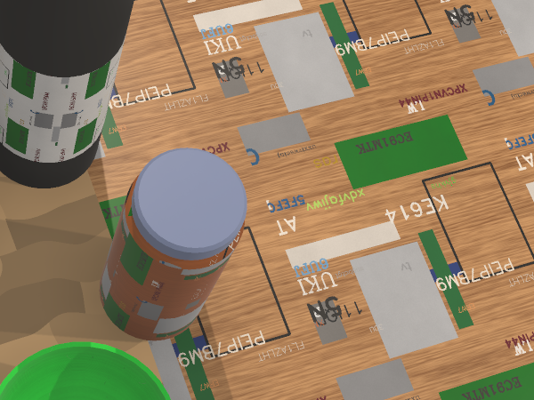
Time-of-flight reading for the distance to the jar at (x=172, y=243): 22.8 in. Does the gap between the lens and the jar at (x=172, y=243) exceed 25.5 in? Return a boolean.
false
